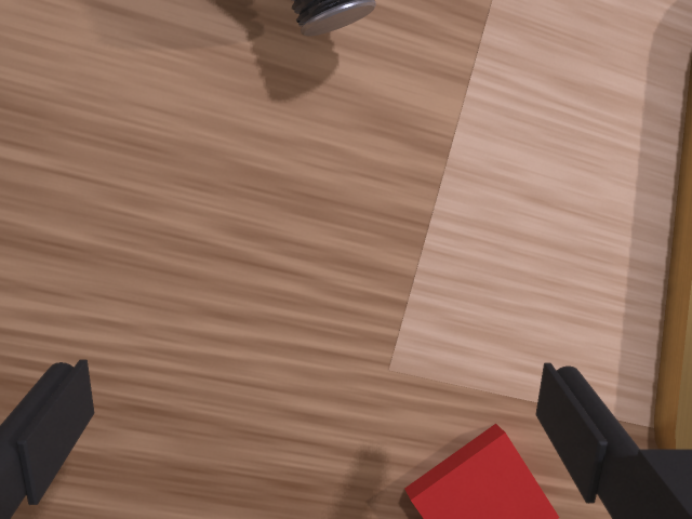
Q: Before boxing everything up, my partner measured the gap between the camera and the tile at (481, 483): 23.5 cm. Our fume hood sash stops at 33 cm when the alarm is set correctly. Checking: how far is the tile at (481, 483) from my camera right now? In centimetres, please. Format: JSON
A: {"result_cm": 23.5}
